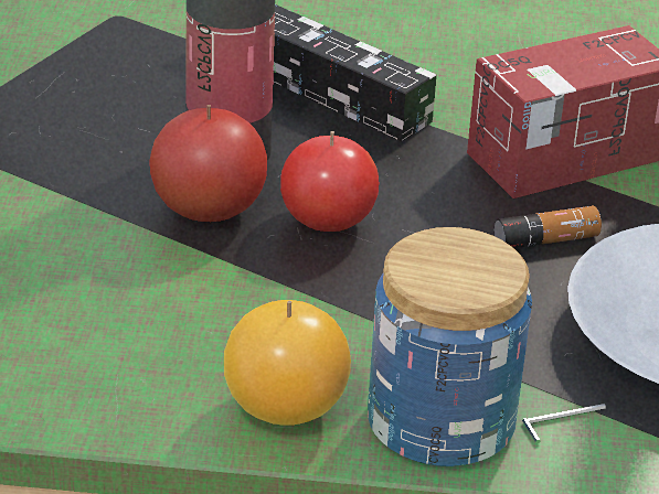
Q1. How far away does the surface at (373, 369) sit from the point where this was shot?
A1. Approx. 103.7 centimetres

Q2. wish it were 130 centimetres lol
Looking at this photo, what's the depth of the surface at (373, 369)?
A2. Approx. 103.7 centimetres

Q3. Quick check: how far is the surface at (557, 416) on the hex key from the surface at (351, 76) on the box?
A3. Approx. 35.5 centimetres

